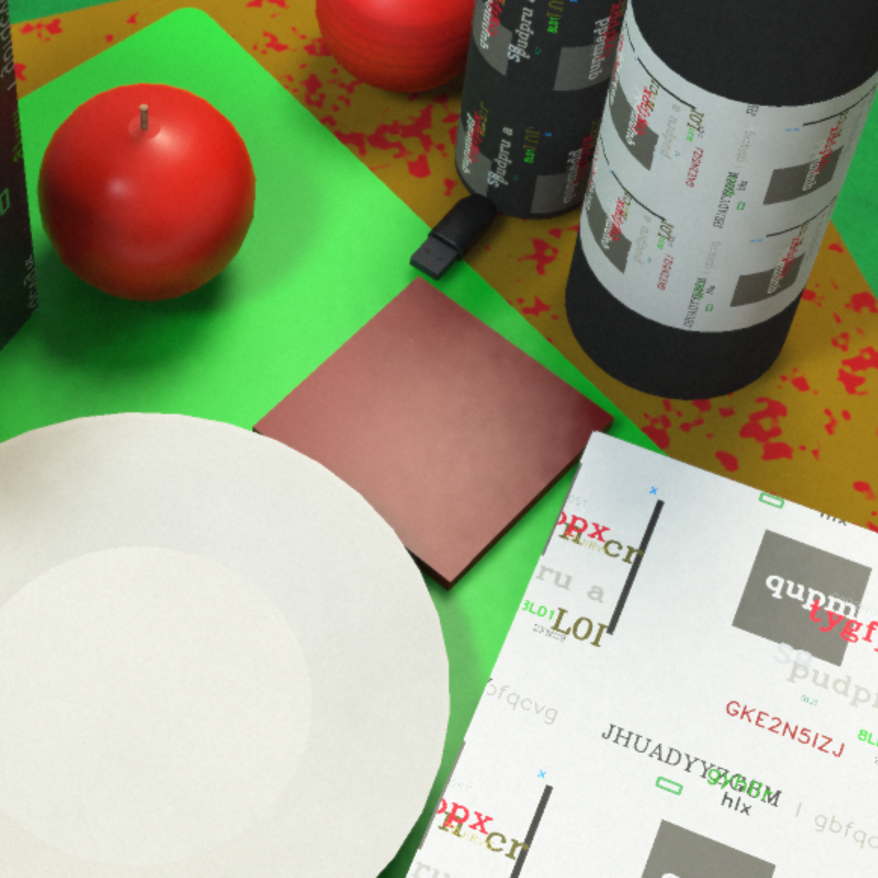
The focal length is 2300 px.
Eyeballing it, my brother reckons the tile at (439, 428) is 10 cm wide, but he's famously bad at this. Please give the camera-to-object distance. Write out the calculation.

True span ~ 8.4 cm
Edge pixels: (340, 347), (532, 506)
Span in pixels = sqrt((532 - 340)**2 + (506 - 347)**2) = 249 px
Distance from the camera = focal length * true span / span in pixels = 2300 * 8.4 / 249 = 77.6 cm
